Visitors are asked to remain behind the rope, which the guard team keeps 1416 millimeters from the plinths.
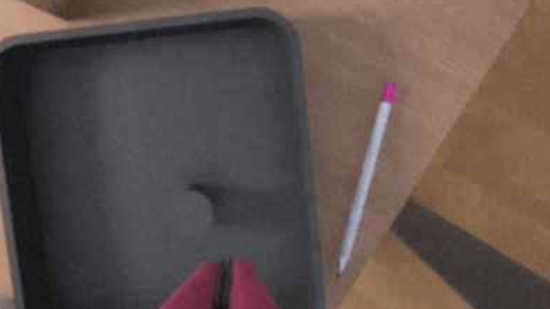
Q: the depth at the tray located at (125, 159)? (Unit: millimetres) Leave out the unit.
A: 297
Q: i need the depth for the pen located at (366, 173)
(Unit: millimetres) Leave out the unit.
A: 303
